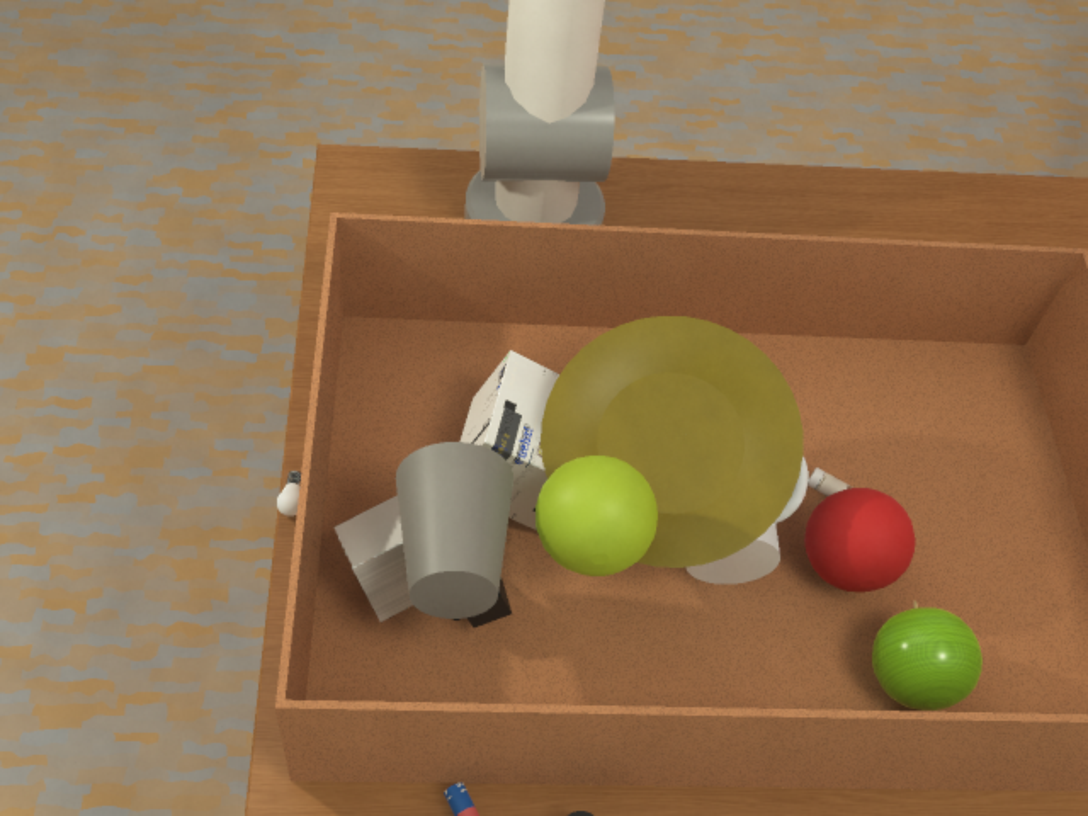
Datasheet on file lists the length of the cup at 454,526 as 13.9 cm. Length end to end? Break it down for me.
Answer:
Physical size ≈ 13.9 cm, as given
So the length is 13.9 cm.
